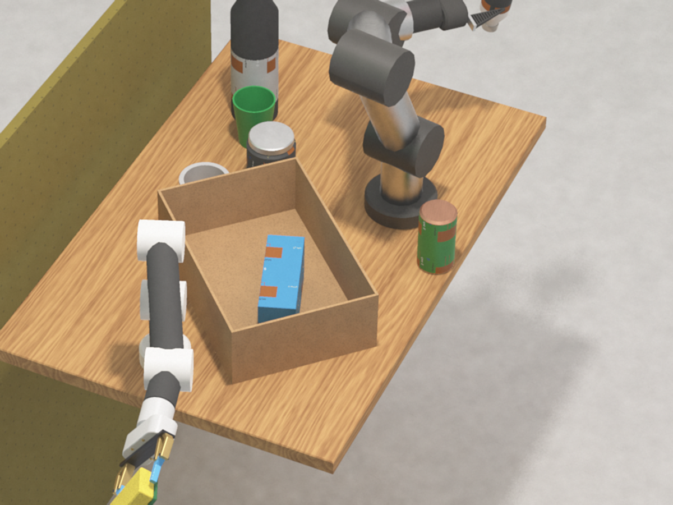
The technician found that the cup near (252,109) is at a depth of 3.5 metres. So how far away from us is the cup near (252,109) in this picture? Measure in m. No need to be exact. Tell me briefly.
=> 3.5 metres, going by the figure you gave.
